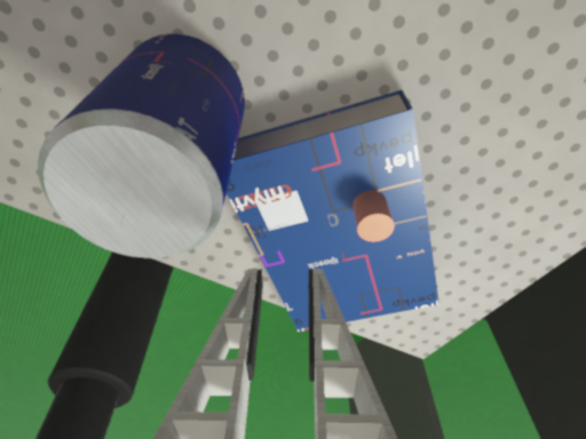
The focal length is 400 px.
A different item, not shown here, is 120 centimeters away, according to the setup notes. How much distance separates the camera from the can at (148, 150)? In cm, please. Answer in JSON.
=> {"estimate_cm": 14.8}
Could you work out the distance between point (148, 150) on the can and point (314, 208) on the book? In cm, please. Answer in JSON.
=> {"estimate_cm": 13.9}
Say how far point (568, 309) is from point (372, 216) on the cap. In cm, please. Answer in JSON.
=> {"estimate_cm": 41}
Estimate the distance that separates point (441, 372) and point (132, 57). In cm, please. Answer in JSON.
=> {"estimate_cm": 236.4}
